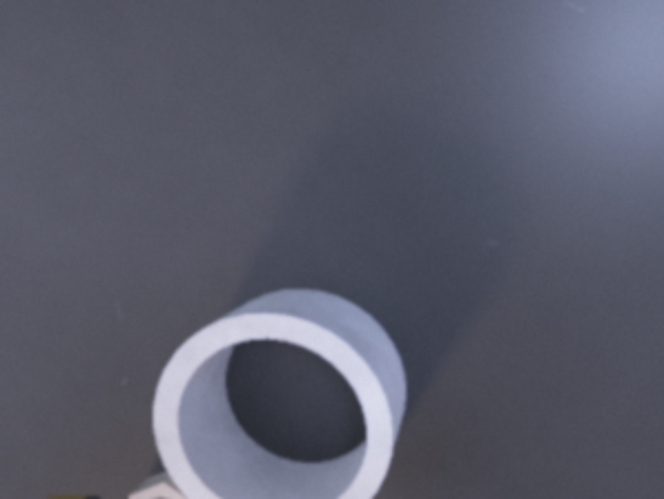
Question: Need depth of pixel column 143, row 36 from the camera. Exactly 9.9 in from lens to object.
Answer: 9.9 in

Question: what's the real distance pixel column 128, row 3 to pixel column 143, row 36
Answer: about 0.5 in

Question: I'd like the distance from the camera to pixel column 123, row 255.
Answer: about 10.4 in

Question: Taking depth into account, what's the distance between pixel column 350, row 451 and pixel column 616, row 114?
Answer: about 6.6 in

